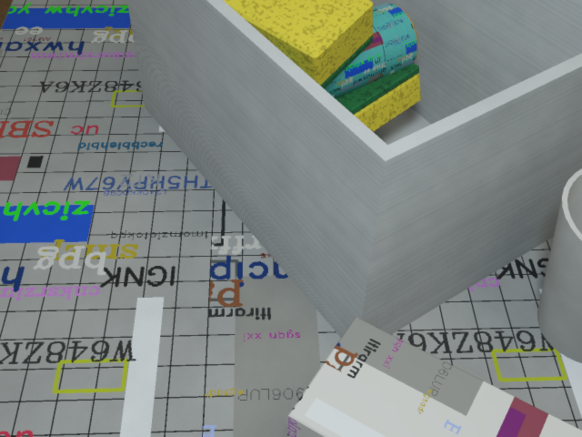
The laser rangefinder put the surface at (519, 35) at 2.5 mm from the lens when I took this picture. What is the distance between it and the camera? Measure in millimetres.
Roughly 501 mm. The 2.5 mm figure must have the wrong number or unit.
